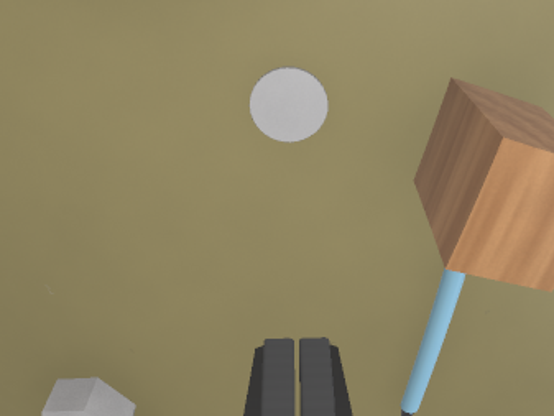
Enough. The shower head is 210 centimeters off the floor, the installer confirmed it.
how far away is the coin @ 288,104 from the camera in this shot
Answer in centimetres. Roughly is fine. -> Roughly 16 centimeters.
